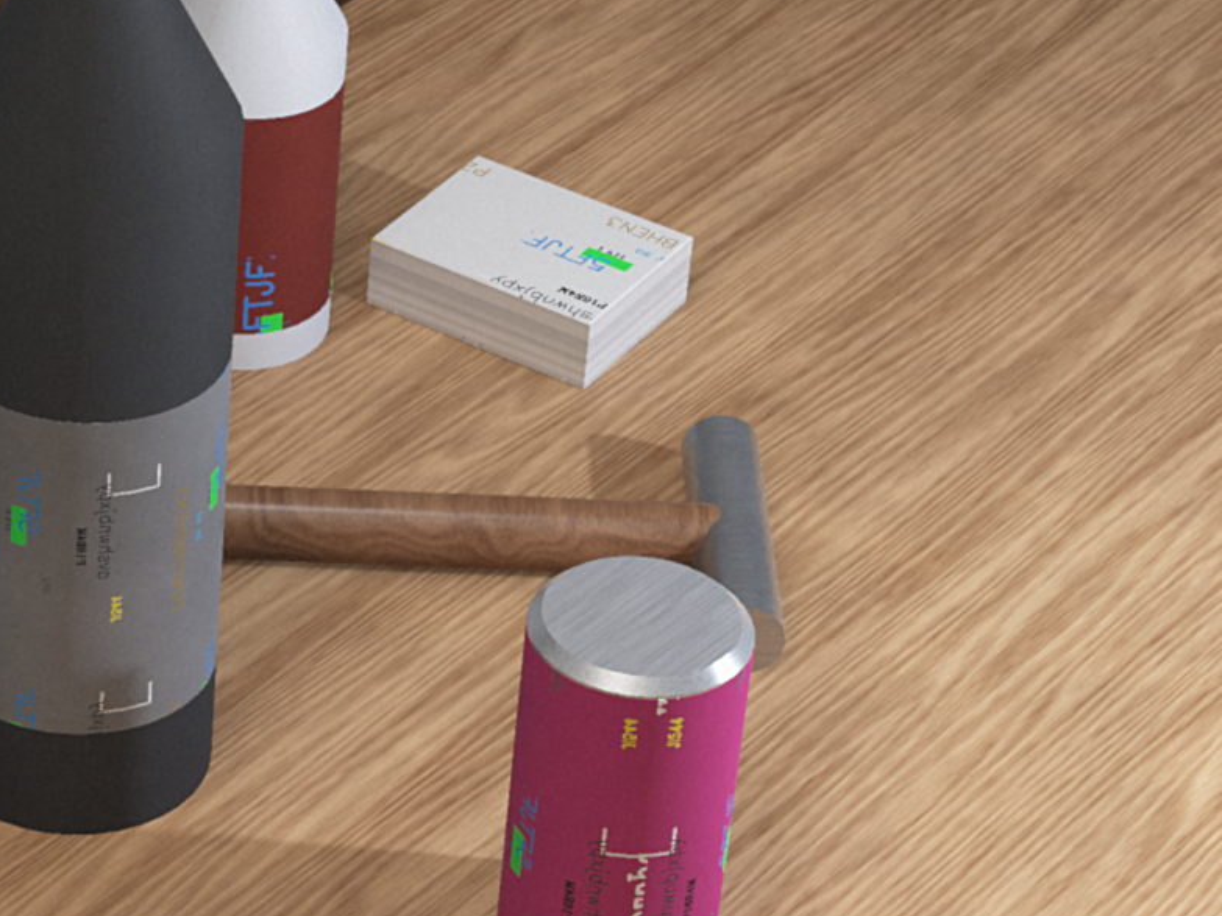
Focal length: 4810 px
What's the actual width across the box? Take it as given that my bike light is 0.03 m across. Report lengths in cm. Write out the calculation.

Depth ≈ 172.5 cm
Edges: (396, 220), (661, 322)
Span in the image = sqrt((661 - 396)^2 + (322 - 220)^2) = 284 px
Actual span = depth * span in the image / focal length = 172.5 * 284 / 4810 = 10.2 cm
